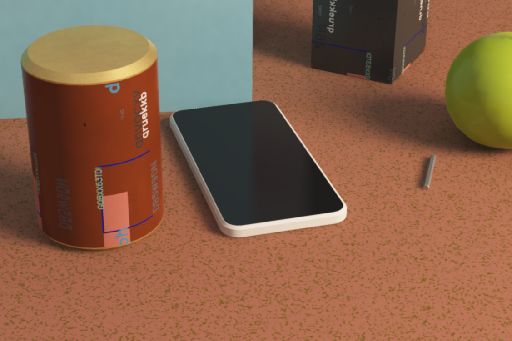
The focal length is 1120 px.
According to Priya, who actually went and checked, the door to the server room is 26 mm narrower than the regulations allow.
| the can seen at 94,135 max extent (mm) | 126 |
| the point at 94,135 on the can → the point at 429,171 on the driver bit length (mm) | 226 |
